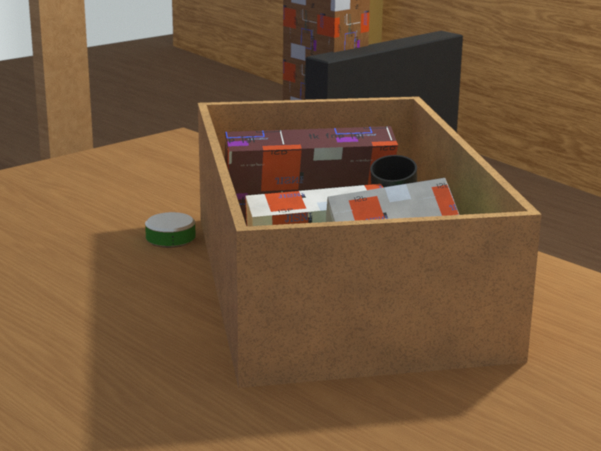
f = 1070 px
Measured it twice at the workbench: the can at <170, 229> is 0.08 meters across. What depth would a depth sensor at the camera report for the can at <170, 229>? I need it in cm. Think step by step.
Real span = 8.0 cm (given)
Edge pixels: (145, 230), (195, 230)
Span in pixels = 195 - 145 = 50 px
Depth = focal length × real span / span in pixels = 1070 × 8.0 / 50 = 171.2 cm
